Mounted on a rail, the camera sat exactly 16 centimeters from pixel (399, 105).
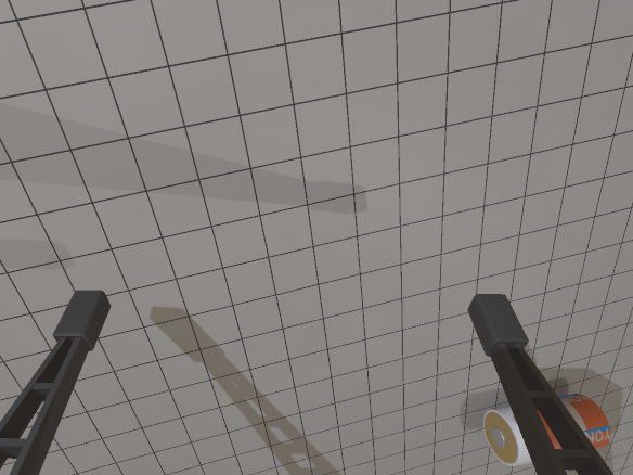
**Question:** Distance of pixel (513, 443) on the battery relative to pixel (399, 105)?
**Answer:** 20.2 centimeters

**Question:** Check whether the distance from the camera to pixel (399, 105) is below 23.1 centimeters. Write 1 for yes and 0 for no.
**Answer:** 1

